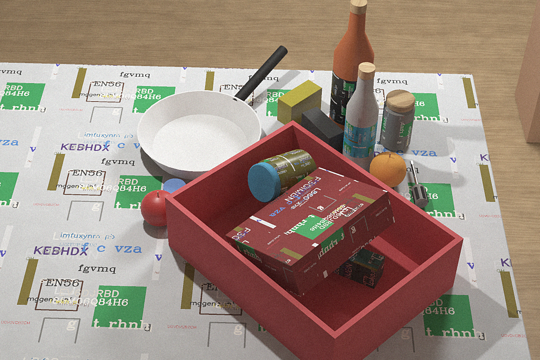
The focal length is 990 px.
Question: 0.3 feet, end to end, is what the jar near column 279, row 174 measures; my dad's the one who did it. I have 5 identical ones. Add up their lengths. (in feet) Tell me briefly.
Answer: It works out to 1.5 feet.

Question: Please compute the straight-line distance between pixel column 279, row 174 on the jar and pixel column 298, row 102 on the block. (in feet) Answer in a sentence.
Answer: The straight-line distance between pixel column 279, row 174 on the jar and pixel column 298, row 102 on the block is 0.8 feet.

